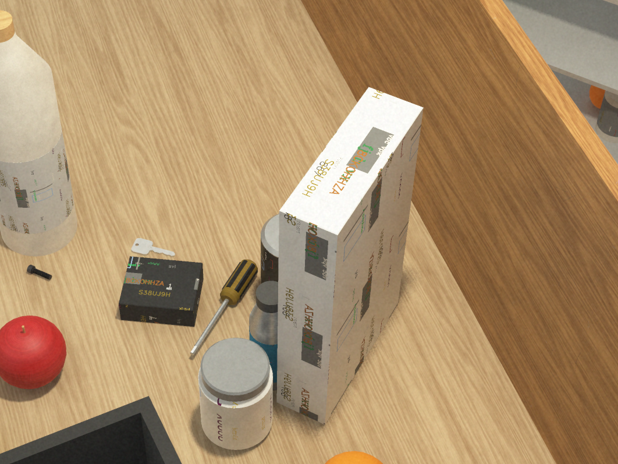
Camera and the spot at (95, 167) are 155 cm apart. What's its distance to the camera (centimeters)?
155 cm
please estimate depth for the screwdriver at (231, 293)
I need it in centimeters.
141 cm
